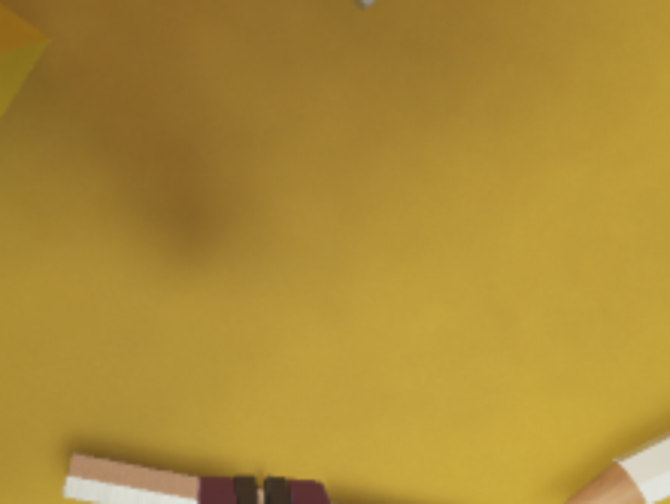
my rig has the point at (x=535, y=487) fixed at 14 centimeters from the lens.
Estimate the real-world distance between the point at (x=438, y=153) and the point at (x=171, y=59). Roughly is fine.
4 centimeters
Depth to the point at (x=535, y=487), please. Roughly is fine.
14 centimeters
